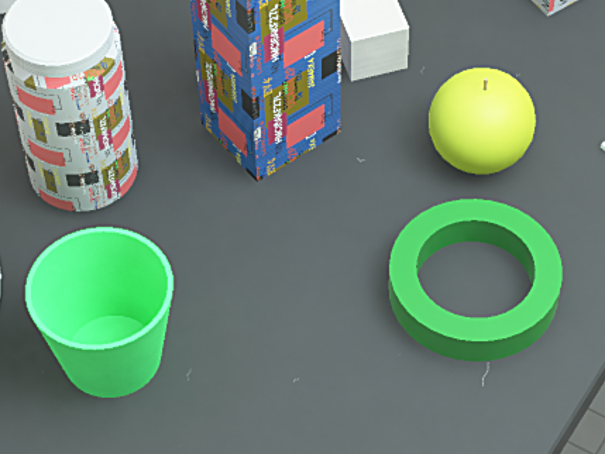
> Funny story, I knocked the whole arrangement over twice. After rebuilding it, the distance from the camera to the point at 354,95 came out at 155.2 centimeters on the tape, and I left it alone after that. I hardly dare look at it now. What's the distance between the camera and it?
155.2 centimeters
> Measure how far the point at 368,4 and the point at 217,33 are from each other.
18.9 centimeters
